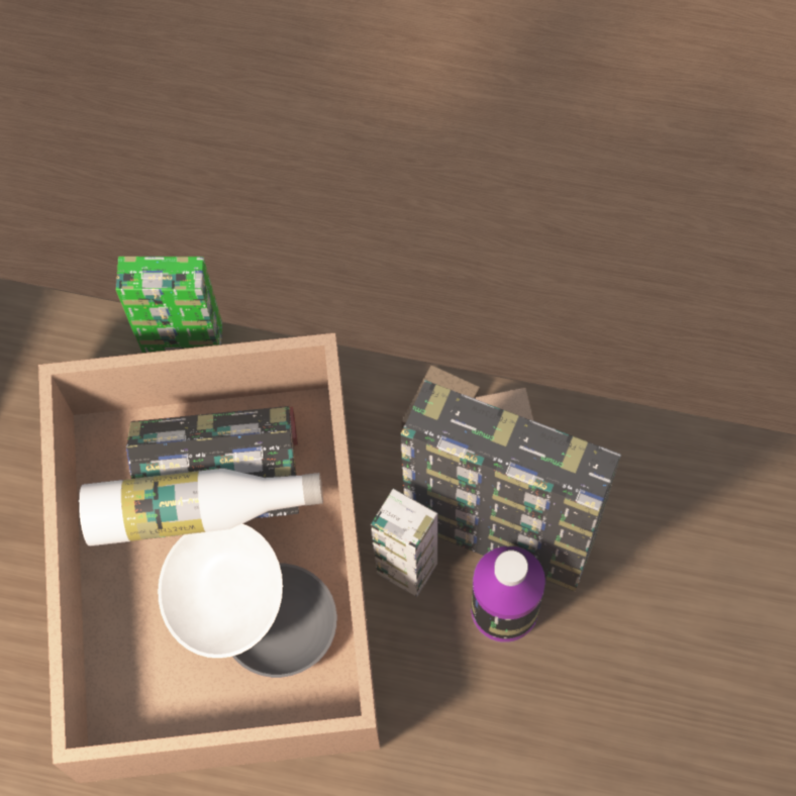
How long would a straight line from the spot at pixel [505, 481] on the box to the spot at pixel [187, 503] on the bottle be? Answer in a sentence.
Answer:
It's about 32 cm.
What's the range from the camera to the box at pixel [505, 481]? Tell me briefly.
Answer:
Approximately 154 cm.
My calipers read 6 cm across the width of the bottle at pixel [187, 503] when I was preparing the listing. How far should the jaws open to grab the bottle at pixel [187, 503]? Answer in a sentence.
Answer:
That's given as 6 cm.
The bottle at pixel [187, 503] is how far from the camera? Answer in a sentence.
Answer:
It's 173 cm away.
